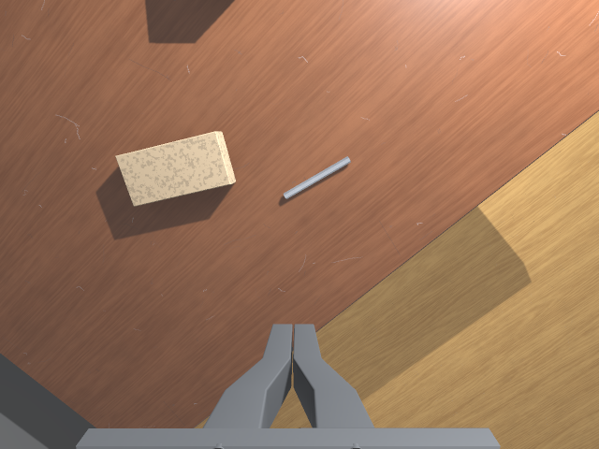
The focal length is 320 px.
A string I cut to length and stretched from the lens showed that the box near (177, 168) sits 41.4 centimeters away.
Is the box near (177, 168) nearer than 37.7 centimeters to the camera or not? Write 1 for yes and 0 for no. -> 0
